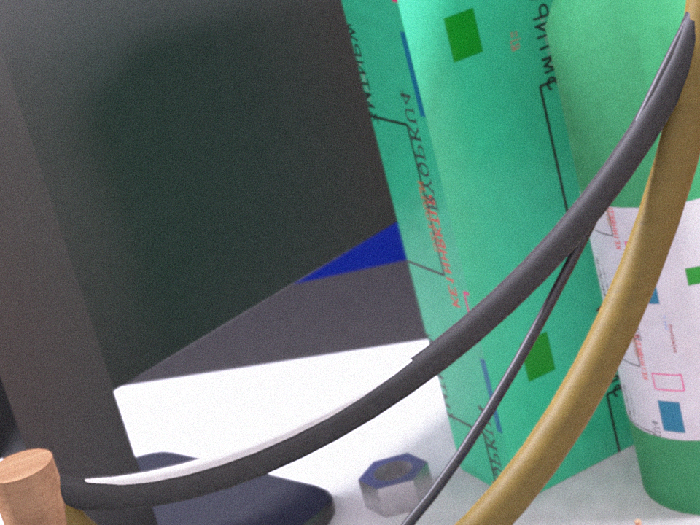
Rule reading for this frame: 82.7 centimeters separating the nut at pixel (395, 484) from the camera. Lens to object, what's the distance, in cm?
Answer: 82.7 cm
